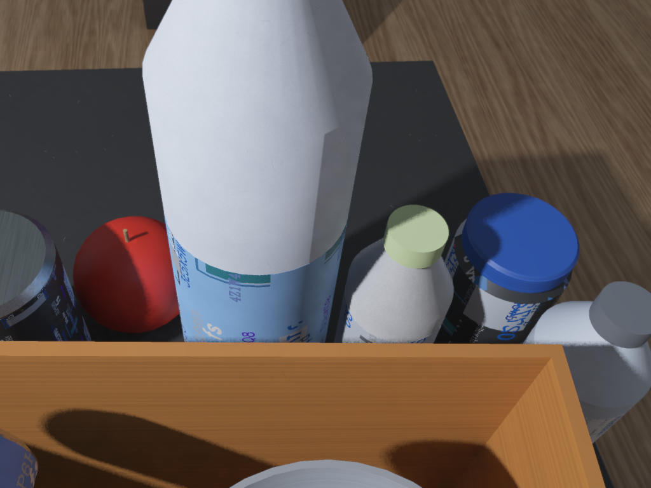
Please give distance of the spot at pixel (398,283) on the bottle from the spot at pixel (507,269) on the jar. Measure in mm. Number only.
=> 71
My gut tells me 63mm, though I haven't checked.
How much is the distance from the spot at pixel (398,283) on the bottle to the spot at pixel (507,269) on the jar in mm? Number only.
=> 71
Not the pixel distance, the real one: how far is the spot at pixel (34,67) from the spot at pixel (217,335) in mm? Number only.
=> 1497
